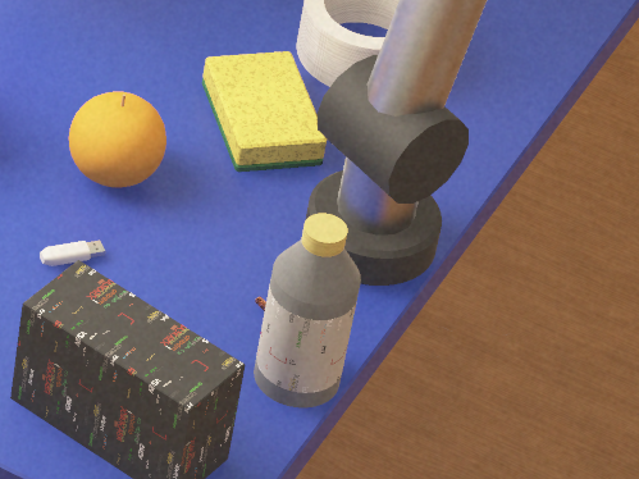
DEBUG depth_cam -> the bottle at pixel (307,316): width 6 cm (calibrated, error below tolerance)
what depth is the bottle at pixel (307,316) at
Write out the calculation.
Physical size ≈ 6.0 cm (from the question)
Opposite edges: (267, 301), (352, 318)
Size in pixels = √((352 - 267)² + (318 - 301)²) = 87 px
Focal length ≈ 3790 px
Distance from the camera = focal length × physical size / size in pixels = 3790 × 6.0 / 87 = 261.4 cm
